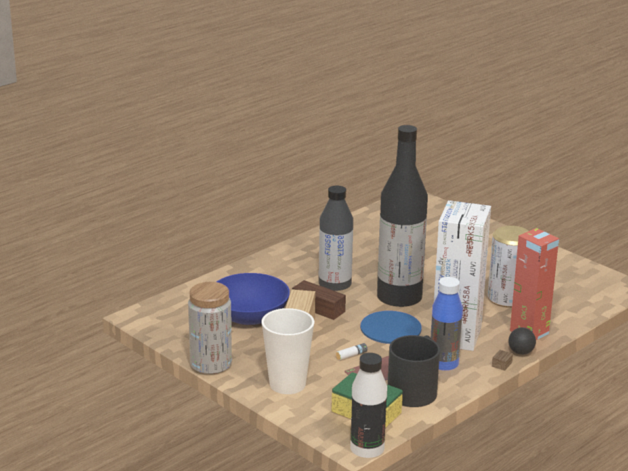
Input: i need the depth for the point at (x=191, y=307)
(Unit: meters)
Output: 1.98 m
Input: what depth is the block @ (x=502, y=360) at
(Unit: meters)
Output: 2.04 m
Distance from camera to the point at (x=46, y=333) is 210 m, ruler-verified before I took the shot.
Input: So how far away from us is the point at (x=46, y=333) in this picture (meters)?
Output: About 3.56 m, going by the photo. Is 210 m a typo?
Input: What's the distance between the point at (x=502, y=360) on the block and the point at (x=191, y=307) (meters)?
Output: 0.48 m
